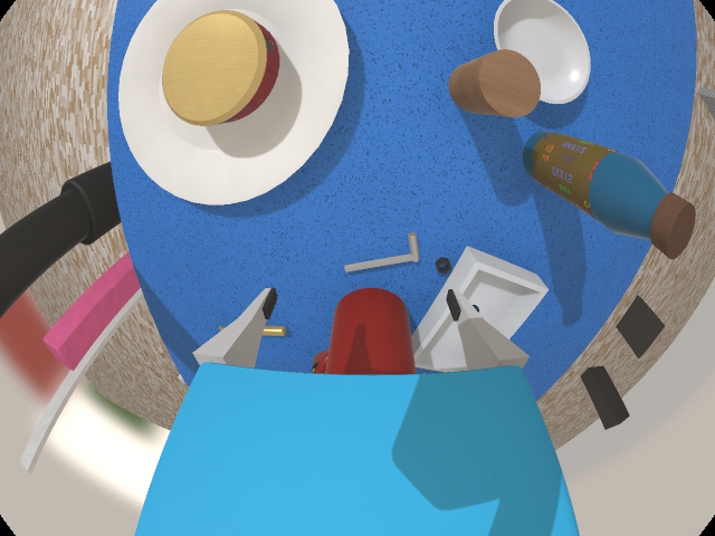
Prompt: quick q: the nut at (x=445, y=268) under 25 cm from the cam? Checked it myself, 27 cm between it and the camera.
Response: Nope

